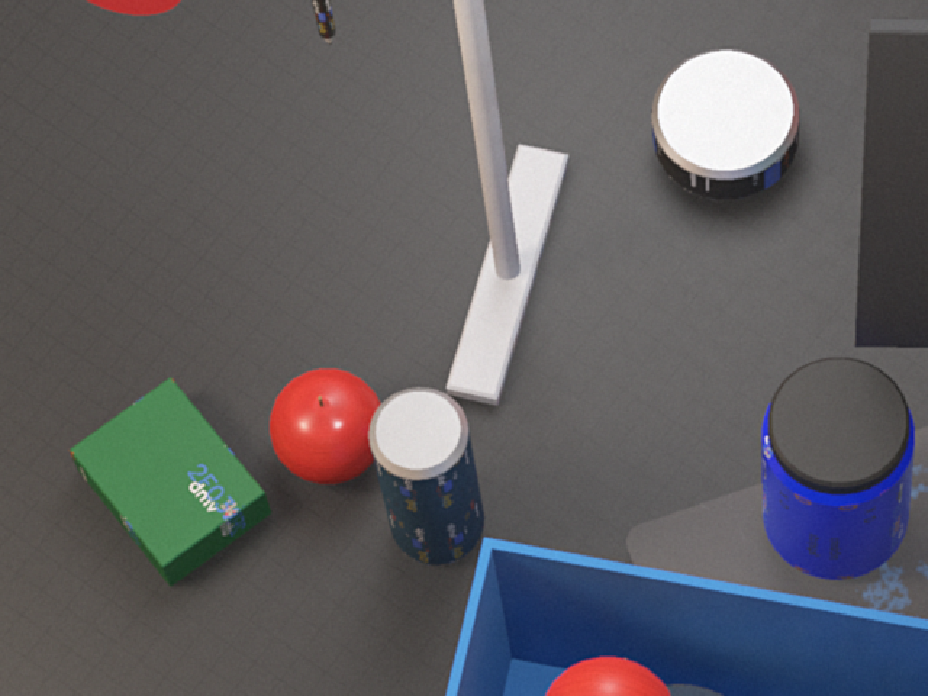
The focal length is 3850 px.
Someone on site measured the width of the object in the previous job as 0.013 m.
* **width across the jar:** 0.08 m
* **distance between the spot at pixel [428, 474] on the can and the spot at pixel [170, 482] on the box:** 0.19 m
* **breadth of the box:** 0.1 m
